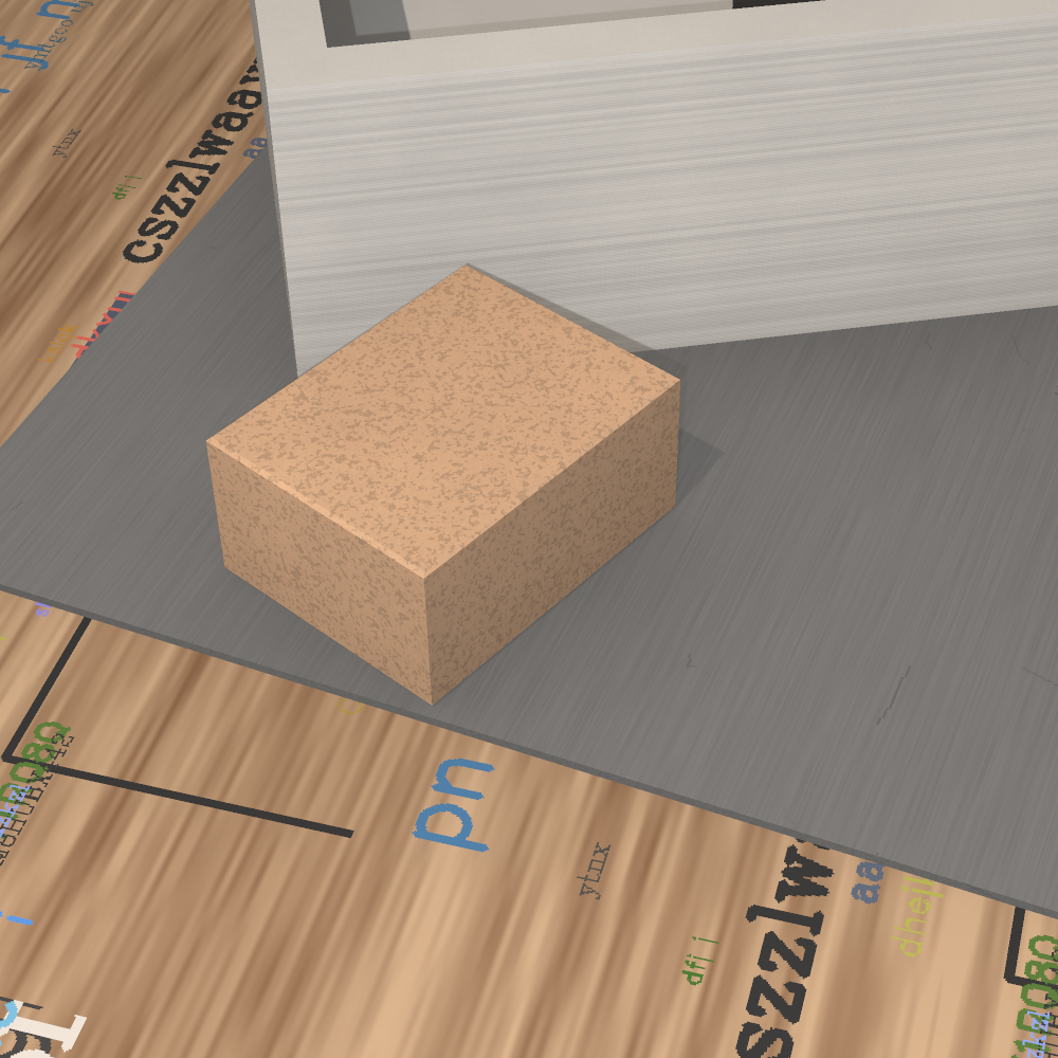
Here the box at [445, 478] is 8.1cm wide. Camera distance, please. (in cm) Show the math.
Physical size = 8.1 cm (as stated)
Endpoints: (281, 604), (603, 339)
Apparent size = sqrt((603 - 281)^2 + (604 - 339)^2) = 417 px
Focal length: about 2290 px
Distance from the camera = focal length * physical size / apparent size = 2290 * 8.1 / 417 = 44.5 cm
